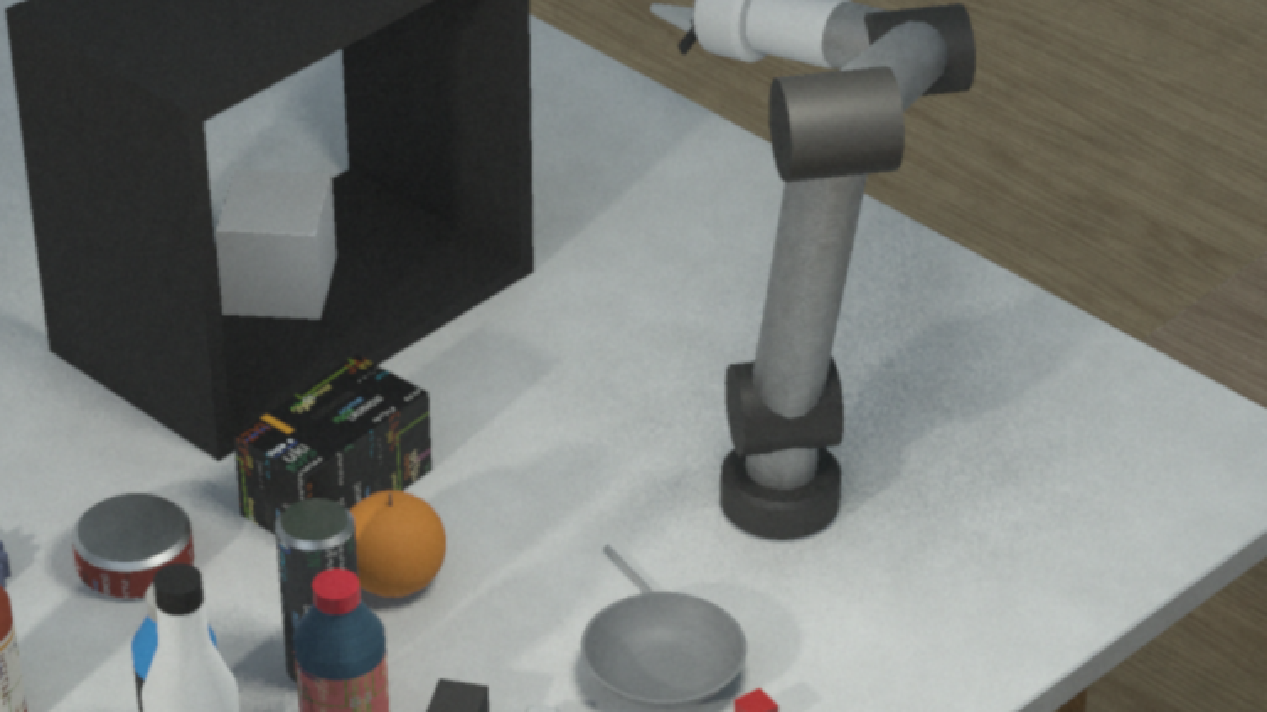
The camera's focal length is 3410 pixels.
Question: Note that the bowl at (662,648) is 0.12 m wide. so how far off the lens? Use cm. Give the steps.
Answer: Real span = 12.0 cm (given)
Edge pixels: (580, 650), (747, 650)
Span in pixels = 747 - 580 = 167 px
Distance from the camera = focal length * real span / span in pixels = 3410 * 12.0 / 167 = 245.0 cm
